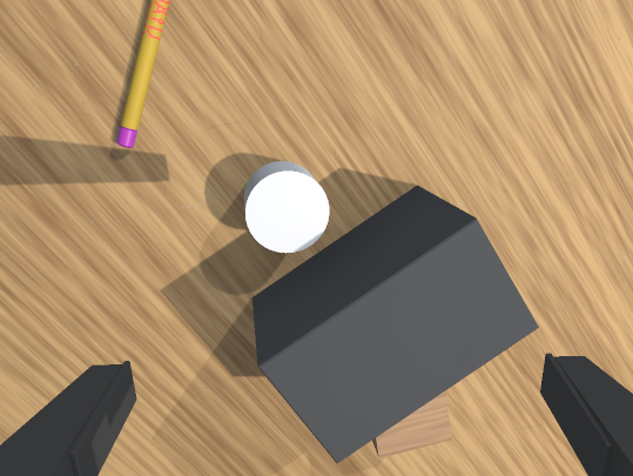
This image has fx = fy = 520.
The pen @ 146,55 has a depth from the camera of 0.255 meters.
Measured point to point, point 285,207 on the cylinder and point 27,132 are 0.137 meters apart.
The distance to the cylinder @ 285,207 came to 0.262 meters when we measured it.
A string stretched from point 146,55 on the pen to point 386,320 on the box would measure 0.172 meters.
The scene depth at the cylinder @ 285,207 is 0.262 meters.
